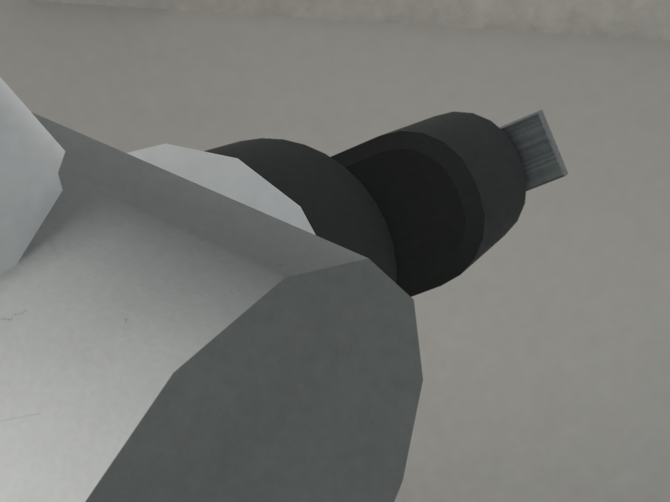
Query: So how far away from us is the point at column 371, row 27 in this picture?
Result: 317.7 cm
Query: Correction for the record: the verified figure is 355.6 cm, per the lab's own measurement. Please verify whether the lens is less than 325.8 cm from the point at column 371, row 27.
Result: no
